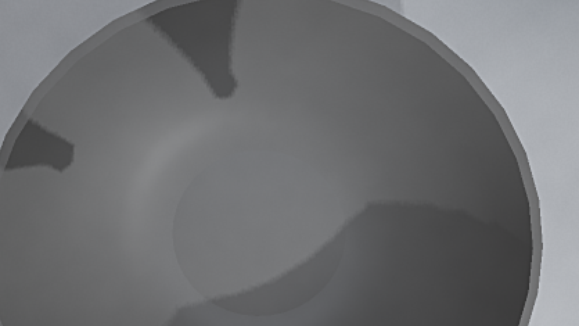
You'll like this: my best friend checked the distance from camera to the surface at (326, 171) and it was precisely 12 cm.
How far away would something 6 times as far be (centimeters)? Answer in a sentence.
That would be 72 cm.
